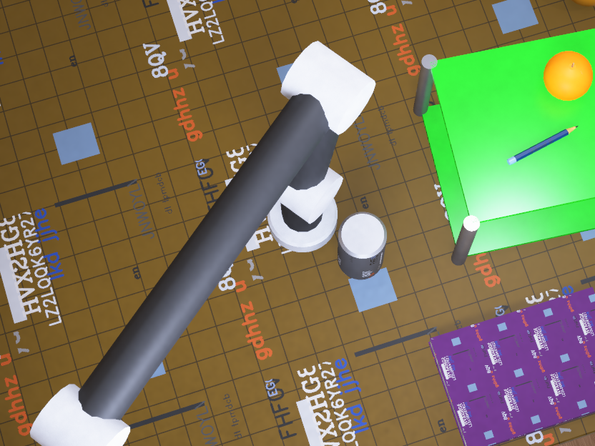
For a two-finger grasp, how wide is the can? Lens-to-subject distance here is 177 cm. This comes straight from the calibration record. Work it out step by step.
Depth = 177.0 cm (your figure)
Edge pixels: (337, 245), (385, 245)
Span in pixels = 385 - 337 = 48 px
Focal length ≈ 1310 px
Real span = depth * span in pixels / focal length = 177.0 * 48 / 1310 = 6.5 cm
